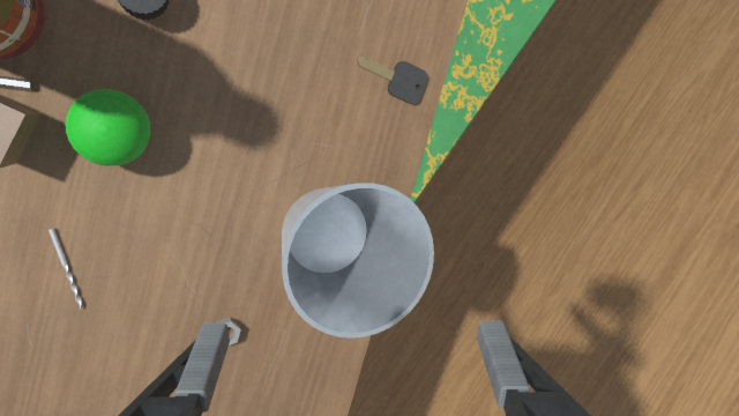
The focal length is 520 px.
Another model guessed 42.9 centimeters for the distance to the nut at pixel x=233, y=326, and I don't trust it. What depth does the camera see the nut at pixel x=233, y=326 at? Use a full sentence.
The range from the camera to the nut at pixel x=233, y=326 is 34.9 centimeters.

